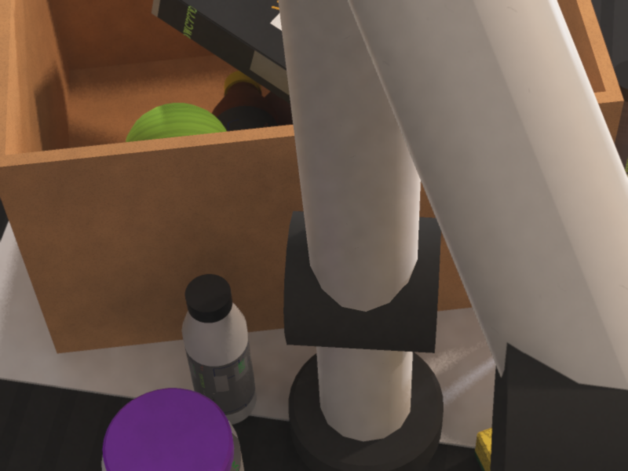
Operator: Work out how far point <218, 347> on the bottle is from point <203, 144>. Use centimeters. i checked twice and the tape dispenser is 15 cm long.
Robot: Approximately 14 cm
